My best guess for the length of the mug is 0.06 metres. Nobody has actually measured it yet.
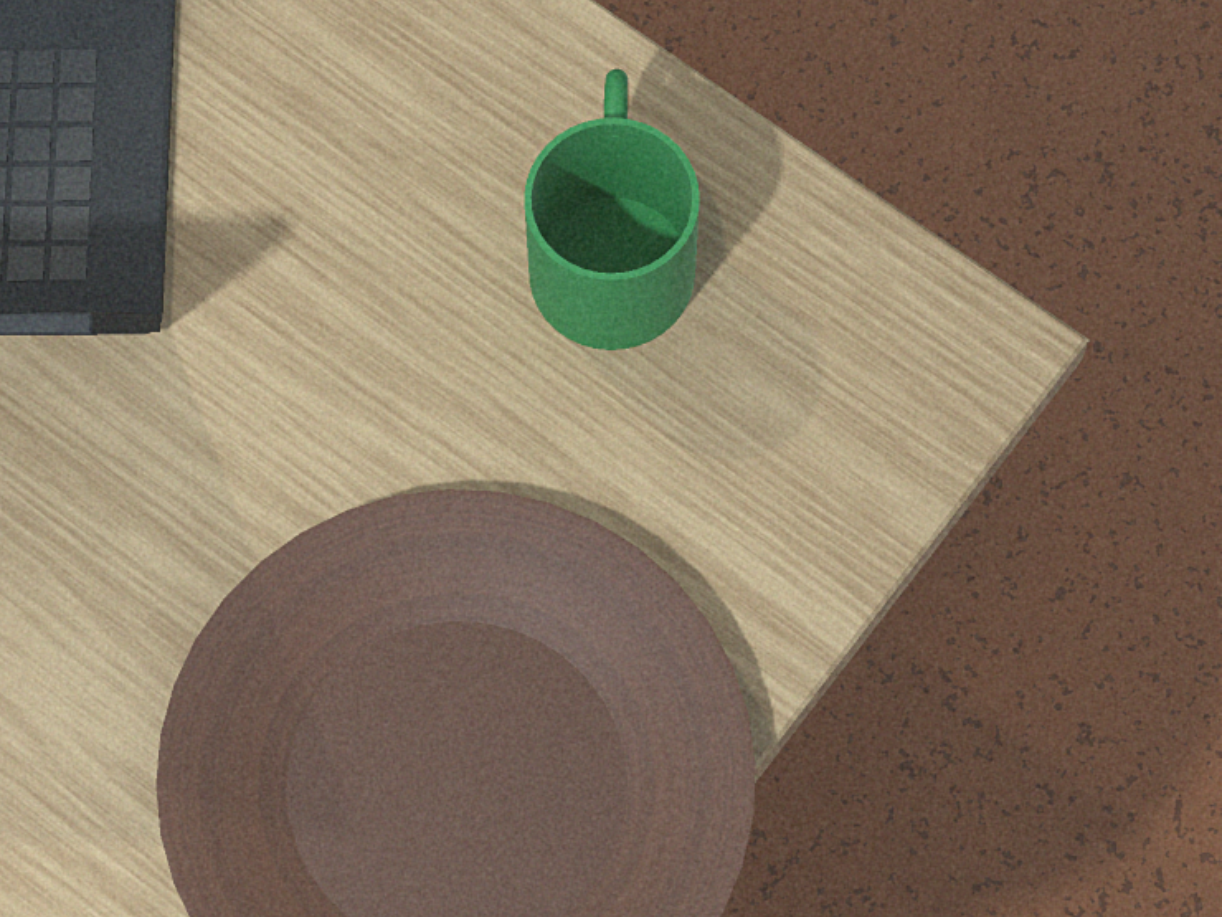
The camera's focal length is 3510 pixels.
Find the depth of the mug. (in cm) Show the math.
Real span ≈ 11.7 cm
Endpoints: (604, 80), (620, 349)
Span in pixels = √((620 − 604)² + (349 − 80)²) = 269 px
Distance from the camera = focal length × real span ÷ span in pixels = 3510 × 11.7 ÷ 269 = 152.7 cm
